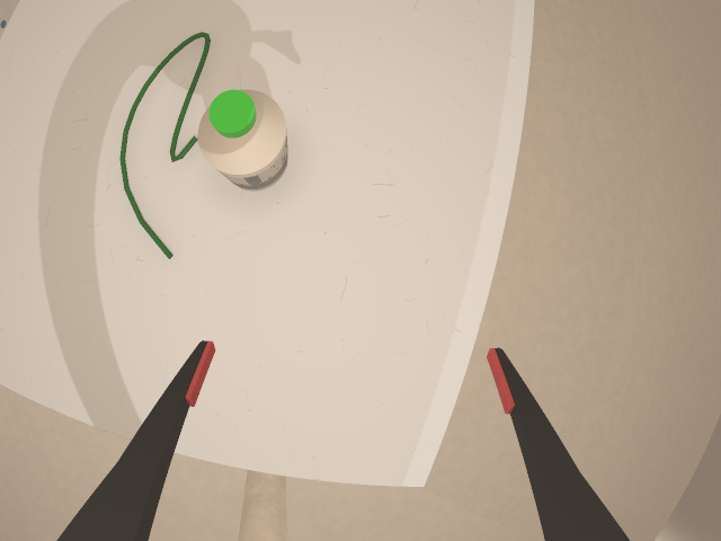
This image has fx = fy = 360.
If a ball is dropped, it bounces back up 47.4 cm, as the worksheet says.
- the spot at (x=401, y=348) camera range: 40.3 cm
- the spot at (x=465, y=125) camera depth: 39 cm
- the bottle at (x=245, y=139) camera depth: 22.4 cm
